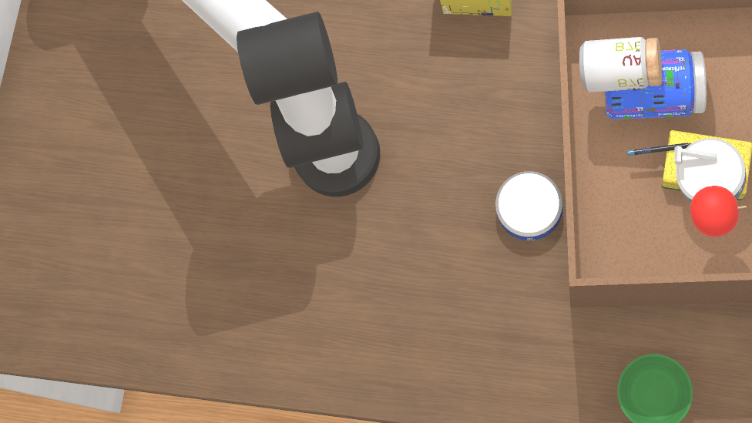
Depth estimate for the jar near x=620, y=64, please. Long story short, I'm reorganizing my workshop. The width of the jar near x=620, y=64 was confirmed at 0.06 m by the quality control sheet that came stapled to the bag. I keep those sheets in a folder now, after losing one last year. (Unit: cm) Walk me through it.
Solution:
Actual size = 6.0 cm, as given
Endpoints: (618, 39), (622, 89)
Size in pixels = √((622 - 618)² + (89 - 39)²) = 50 px
Focal length ≈ 1360 px
Distance = focal length × actual size / size in pixels = 1360 × 6.0 / 50 = 163.2 cm
